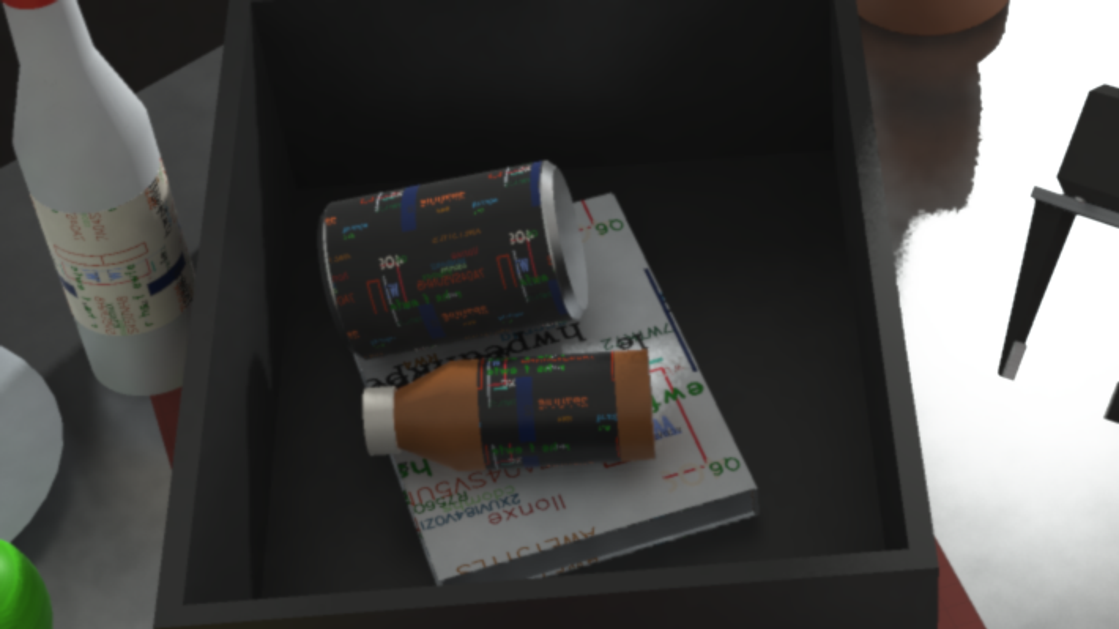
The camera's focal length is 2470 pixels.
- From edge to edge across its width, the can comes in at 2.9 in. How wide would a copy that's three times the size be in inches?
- 8.7 in
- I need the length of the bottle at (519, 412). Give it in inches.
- 5.1 in
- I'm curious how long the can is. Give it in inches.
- 4.8 in
